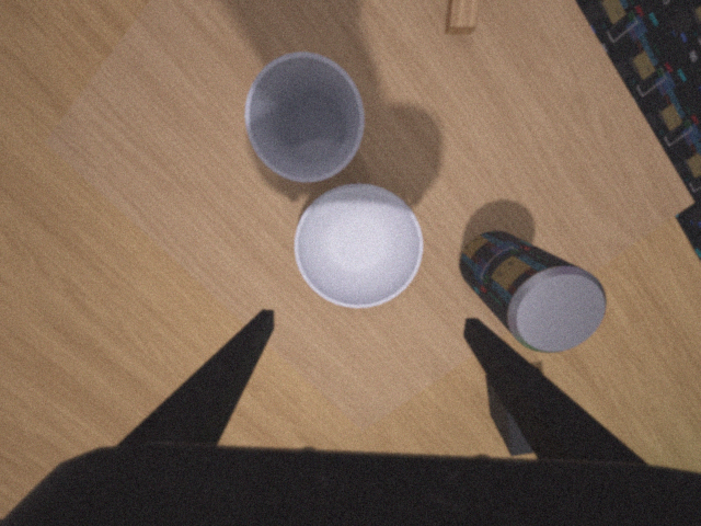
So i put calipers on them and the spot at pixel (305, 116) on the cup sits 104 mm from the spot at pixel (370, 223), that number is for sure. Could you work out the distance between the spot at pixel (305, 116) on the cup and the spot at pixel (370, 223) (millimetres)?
104 mm.
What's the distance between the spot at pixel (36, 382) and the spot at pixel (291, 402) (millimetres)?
About 284 mm.
